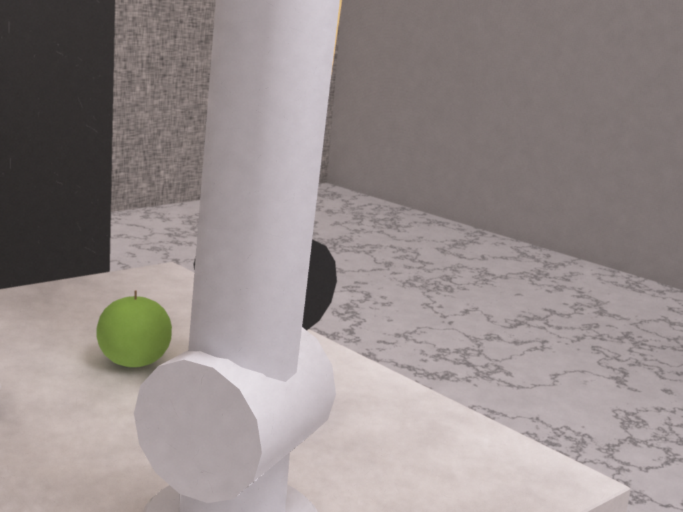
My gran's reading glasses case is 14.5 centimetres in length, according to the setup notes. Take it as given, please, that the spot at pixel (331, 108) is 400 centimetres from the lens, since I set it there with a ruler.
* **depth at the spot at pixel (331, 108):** 400 centimetres.
